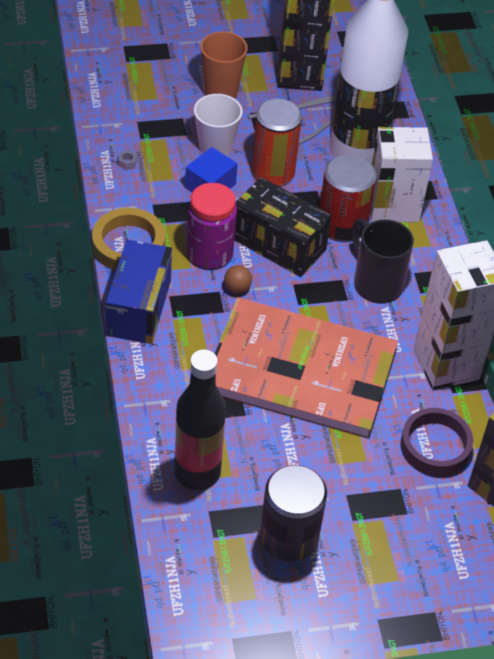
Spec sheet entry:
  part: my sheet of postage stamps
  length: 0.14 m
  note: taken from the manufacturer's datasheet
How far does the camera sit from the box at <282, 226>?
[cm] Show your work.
True size ≈ 14.8 cm
Edge pixels: (236, 201), (324, 250)
Apparent size = √((324 − 236)² + (250 − 201)²) = 101 px
Focal length ≈ 1490 px
Distance = focal length × true size / apparent size = 1490 × 14.8 / 101 = 218.3 cm
